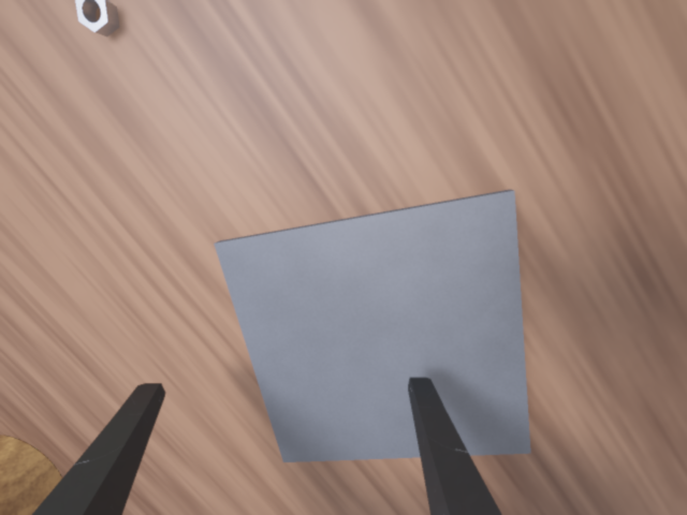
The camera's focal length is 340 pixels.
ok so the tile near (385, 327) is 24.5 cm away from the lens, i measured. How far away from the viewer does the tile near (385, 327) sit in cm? 24.5 cm
